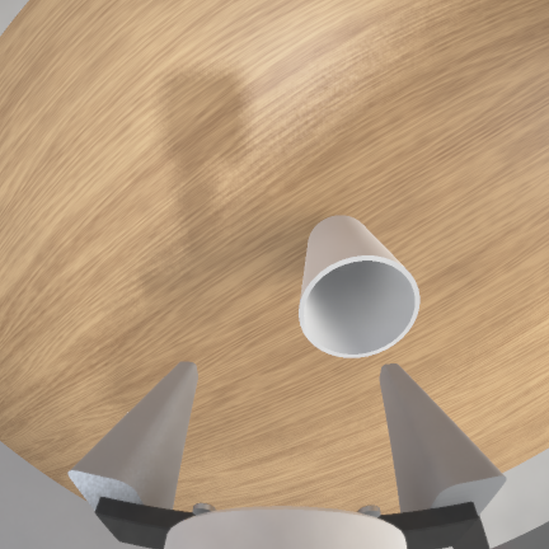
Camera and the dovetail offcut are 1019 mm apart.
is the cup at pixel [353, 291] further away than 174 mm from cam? yes
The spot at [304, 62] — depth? 213 mm
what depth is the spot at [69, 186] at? 256 mm
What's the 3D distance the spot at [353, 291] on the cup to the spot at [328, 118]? 126 mm
